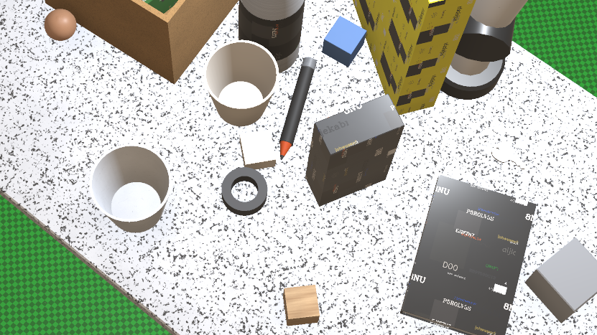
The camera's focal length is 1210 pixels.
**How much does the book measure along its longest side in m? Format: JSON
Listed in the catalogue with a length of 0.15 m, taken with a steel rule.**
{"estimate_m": 0.15}

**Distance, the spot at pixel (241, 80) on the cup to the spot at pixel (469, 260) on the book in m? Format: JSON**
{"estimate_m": 0.3}

